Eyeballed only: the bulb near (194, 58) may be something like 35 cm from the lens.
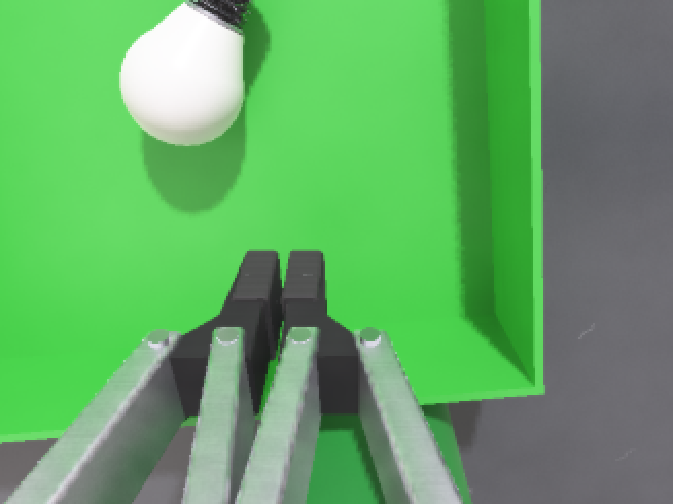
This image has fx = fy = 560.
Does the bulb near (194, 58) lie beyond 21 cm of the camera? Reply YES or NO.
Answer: NO
